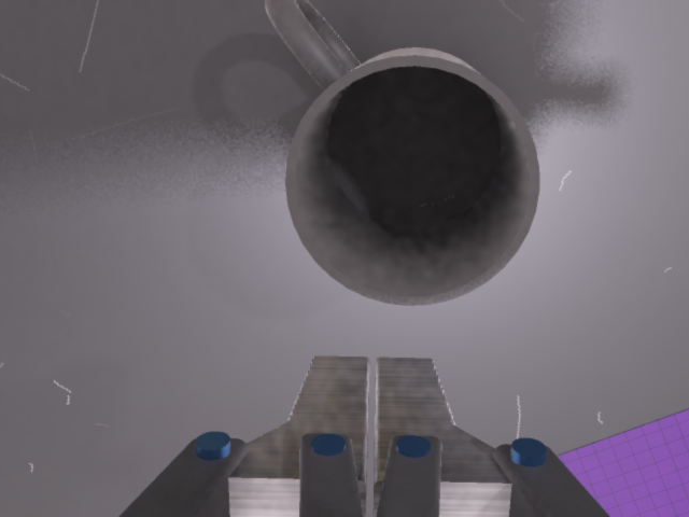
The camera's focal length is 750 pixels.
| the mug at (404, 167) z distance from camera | 0.306 metres |
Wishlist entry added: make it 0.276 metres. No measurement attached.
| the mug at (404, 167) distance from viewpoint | 0.306 metres |
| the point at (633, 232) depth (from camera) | 0.308 metres |
